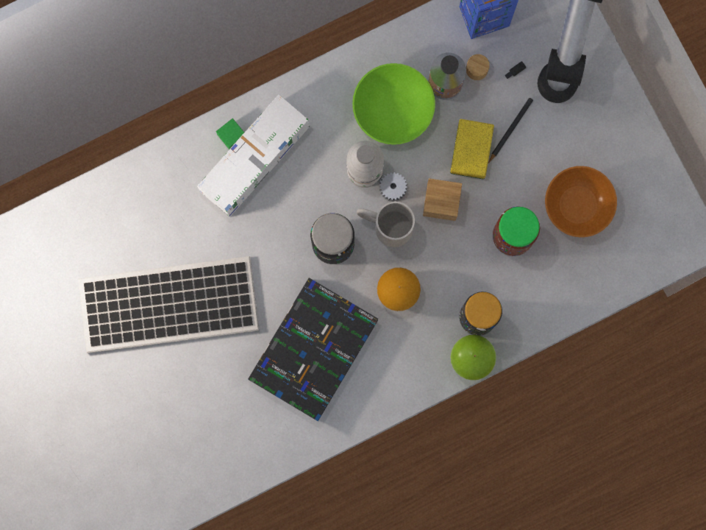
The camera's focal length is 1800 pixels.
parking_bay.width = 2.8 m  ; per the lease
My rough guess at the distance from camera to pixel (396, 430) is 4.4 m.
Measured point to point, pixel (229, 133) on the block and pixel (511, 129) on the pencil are 0.49 m apart.
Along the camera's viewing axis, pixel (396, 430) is 4 m out.
